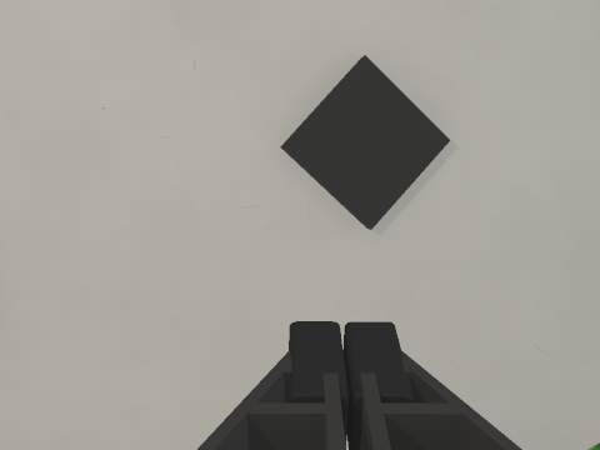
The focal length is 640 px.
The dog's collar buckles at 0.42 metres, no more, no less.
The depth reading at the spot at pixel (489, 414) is 0.4 metres.
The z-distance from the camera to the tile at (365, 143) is 0.365 metres.
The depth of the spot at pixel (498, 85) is 0.386 metres.
